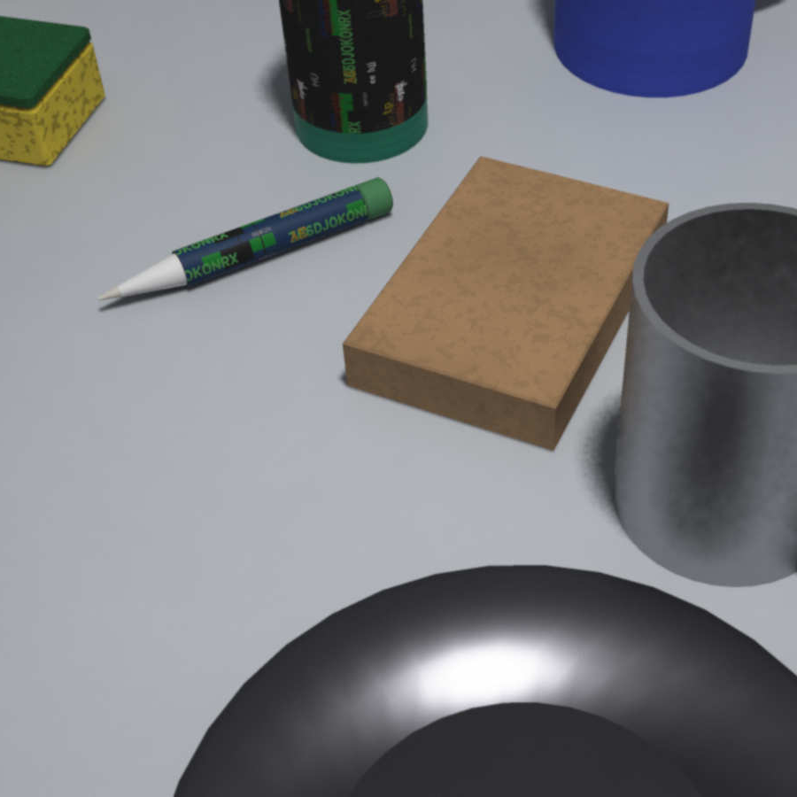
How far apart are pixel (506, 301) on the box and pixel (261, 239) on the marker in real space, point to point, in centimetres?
10.4
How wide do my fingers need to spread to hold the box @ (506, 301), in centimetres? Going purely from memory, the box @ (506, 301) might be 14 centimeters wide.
8
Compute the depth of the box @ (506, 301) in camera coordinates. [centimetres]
46.7
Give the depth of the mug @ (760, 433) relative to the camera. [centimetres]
35.8
